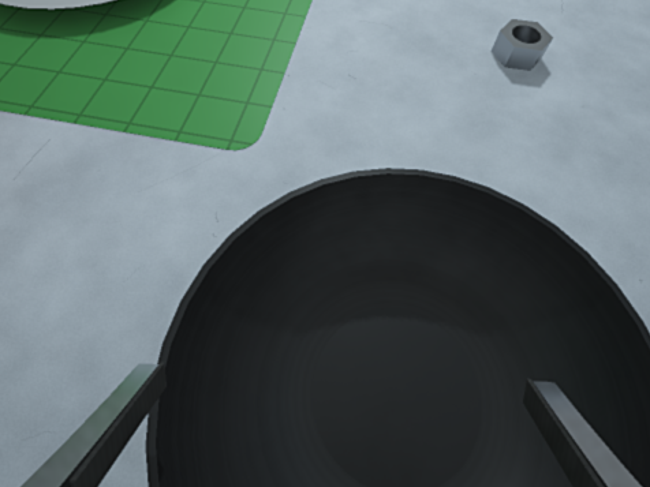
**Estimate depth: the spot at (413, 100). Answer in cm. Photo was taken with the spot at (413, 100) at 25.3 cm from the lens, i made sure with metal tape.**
25.3 cm

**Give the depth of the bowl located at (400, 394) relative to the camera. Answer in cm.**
17.2 cm

